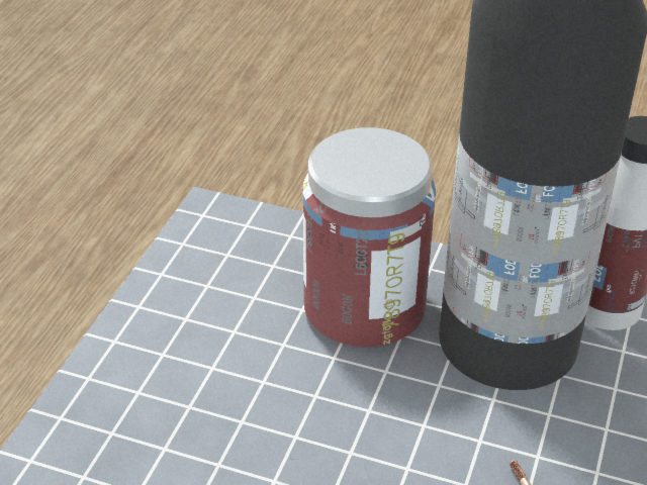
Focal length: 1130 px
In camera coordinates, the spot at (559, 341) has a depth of 66.8 centimeters.
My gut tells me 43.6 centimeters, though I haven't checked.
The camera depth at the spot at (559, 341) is 66.8 centimeters.
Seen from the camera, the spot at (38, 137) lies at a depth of 203.4 centimeters.
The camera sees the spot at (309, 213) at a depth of 66.5 centimeters.
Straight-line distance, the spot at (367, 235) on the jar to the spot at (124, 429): 18.1 centimeters.
